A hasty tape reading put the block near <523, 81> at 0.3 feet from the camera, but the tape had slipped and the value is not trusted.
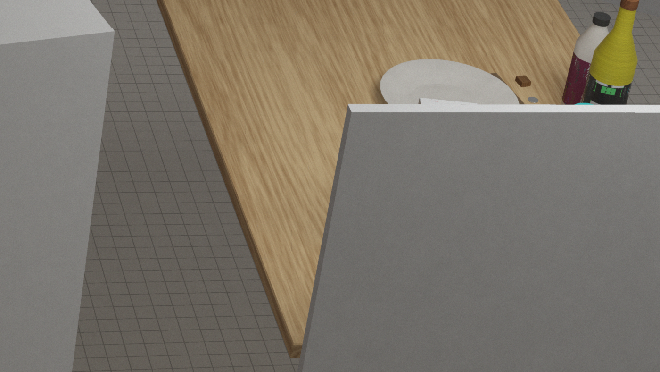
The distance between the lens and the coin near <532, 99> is 14.1 feet.
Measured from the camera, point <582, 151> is 11.2 feet away.
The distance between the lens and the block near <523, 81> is 14.2 feet.
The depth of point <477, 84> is 14.1 feet.
